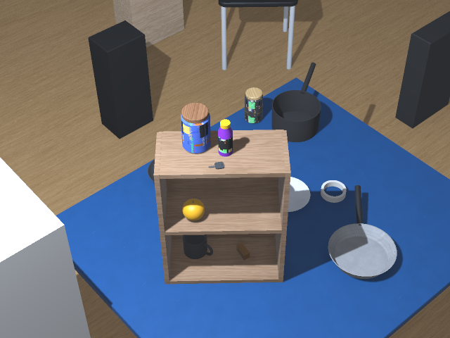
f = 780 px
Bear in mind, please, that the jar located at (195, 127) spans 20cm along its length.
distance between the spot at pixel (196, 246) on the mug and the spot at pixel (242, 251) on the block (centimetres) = 22
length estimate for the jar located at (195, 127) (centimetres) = 20
